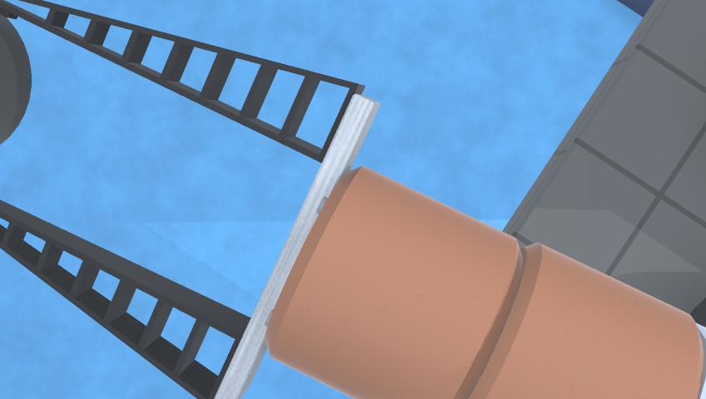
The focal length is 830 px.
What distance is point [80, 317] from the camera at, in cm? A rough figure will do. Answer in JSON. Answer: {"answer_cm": 135}
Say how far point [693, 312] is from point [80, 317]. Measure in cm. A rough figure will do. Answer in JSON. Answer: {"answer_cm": 114}
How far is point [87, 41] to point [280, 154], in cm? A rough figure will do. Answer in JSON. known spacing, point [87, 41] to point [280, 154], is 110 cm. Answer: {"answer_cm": 110}
